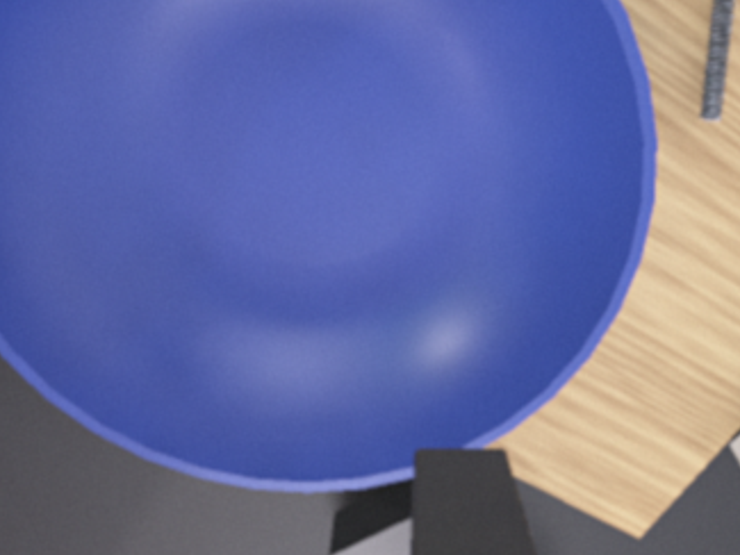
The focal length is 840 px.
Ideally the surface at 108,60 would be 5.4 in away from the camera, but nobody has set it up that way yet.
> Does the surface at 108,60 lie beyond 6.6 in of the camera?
Yes.
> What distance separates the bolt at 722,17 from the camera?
Around 7.6 in.
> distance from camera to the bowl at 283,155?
Around 8.6 in.
